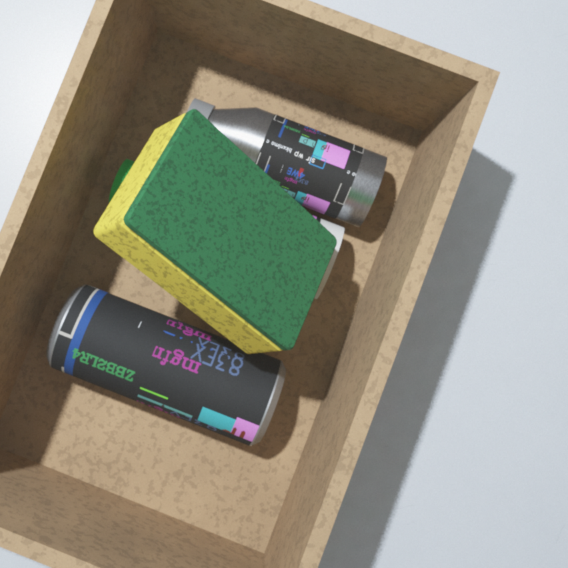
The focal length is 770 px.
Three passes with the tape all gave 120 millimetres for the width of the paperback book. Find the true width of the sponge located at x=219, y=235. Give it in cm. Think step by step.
Distance from the camera ≈ 39.1 cm
Edges: (177, 299), (271, 177)
Apparent size = √((271 − 177)² + (299 − 177)²) = 154 px
Real size = distance from the camera × apparent size ÷ focal length = 39.1 × 154 ÷ 770 = 7.8 cm
